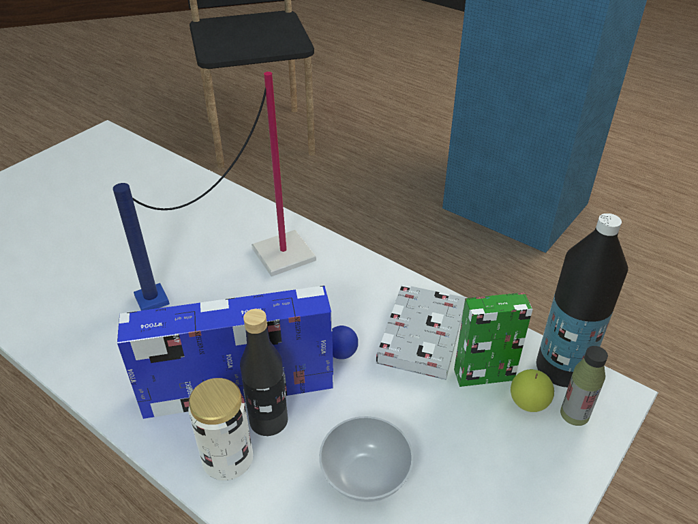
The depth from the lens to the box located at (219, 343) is 38 inches.
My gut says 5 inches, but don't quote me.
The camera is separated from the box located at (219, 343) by 38 inches.
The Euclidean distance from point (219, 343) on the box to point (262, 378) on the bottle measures 4 inches.
